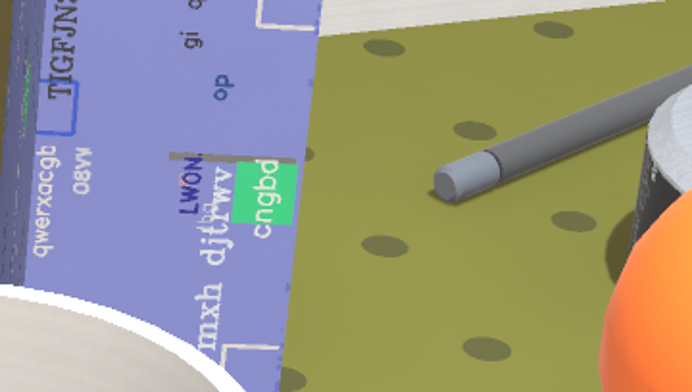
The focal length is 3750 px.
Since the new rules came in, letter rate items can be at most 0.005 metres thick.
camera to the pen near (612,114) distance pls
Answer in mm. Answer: 797
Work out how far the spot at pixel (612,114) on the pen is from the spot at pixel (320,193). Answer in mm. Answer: 72
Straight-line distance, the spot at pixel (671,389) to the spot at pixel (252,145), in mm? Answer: 111
